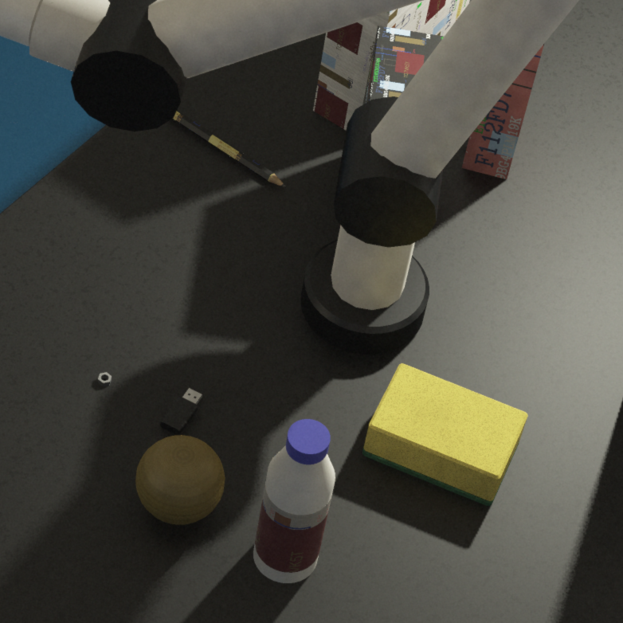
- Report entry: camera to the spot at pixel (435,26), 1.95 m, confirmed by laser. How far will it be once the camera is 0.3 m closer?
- 1.65 m
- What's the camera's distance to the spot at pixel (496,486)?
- 1.7 m
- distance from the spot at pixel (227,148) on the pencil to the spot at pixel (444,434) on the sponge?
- 0.36 m
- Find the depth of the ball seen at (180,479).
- 1.63 m
